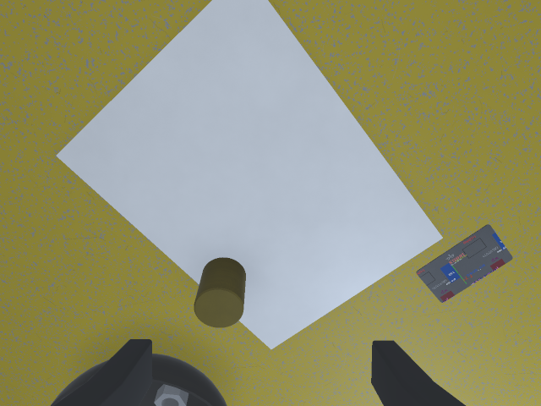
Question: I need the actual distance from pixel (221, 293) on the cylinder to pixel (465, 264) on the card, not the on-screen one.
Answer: 253 millimeters

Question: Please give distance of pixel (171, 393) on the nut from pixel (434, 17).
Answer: 458 millimeters

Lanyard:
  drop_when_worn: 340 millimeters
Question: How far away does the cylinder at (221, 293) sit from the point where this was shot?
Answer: 329 millimeters

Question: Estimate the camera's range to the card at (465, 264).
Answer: 386 millimeters

